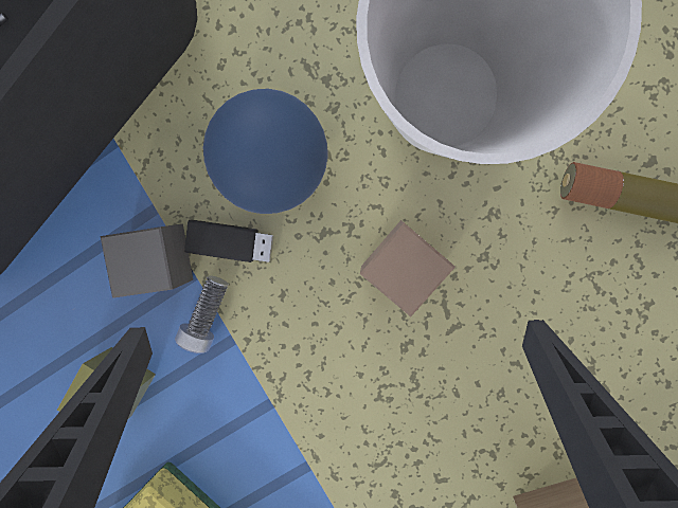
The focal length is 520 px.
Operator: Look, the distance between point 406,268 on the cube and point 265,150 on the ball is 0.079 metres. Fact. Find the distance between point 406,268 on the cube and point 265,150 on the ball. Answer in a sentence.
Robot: I get 0.079 metres.
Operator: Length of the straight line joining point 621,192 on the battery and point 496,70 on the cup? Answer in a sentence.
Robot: It comes to 0.078 metres.
